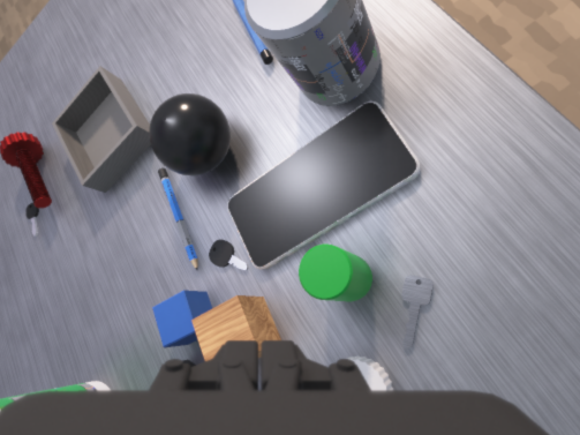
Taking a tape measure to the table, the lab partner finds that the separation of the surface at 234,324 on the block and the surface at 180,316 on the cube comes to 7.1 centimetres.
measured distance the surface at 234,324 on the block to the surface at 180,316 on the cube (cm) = 7.1
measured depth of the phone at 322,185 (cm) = 41.4
